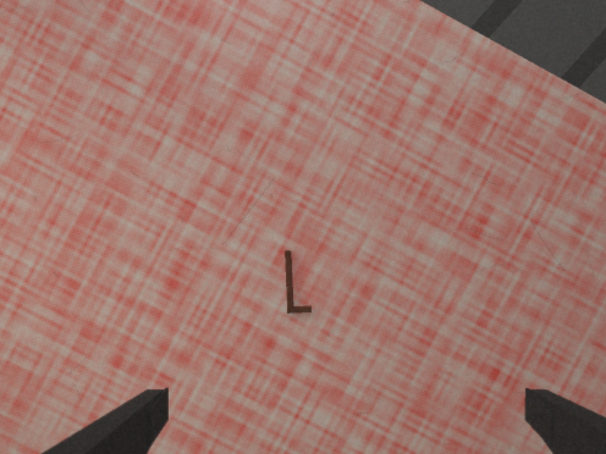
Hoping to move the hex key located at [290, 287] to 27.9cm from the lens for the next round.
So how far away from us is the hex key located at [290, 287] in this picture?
24.2cm.
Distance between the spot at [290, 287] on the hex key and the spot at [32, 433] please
15.5cm.
